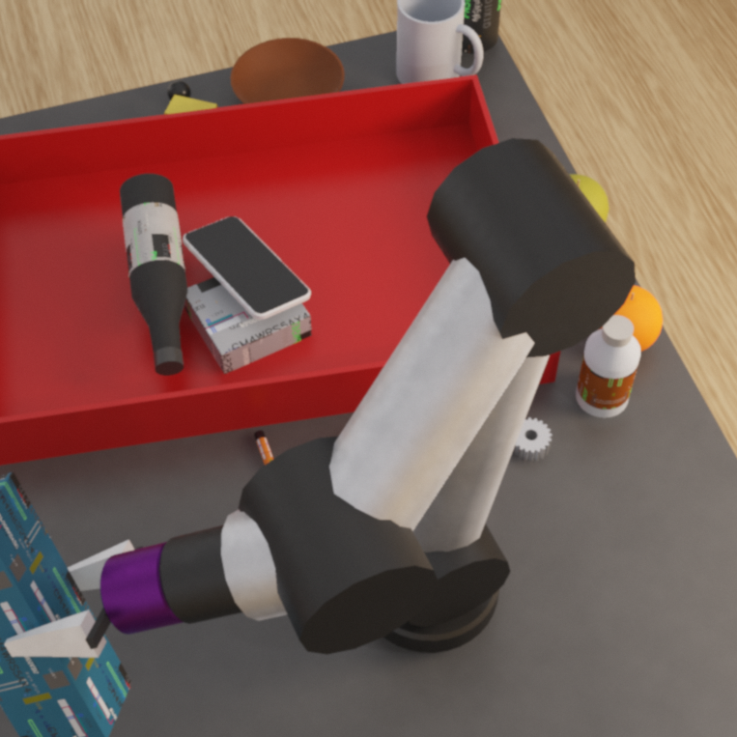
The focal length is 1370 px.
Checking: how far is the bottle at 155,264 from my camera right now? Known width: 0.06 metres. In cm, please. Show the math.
True size = 6.0 cm (given)
Opposite edges: (130, 278), (184, 271)
Size in pixels = sqrt((184 - 130)^2 + (278 - 271)^2) = 54 px
Distance = focal length * true size / size in pixels = 1370 * 6.0 / 54 = 152.2 cm
